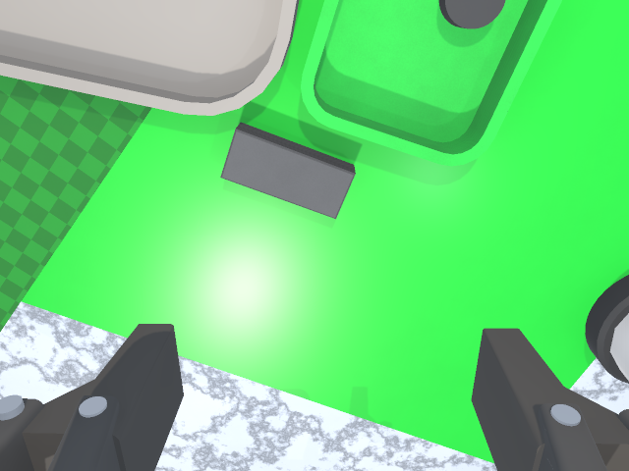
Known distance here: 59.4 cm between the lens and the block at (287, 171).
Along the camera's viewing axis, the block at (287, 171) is 59.4 cm out.
